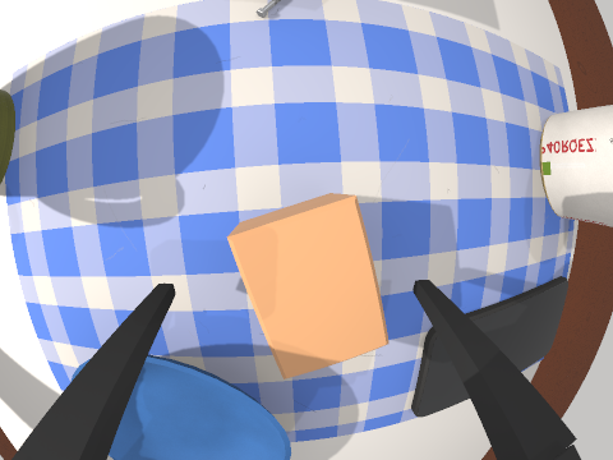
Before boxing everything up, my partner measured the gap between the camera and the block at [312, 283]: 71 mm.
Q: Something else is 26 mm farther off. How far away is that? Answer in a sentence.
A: That would be 97 mm.
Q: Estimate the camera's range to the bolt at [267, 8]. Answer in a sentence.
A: The distance between the lens and the bolt at [267, 8] is 84 mm.
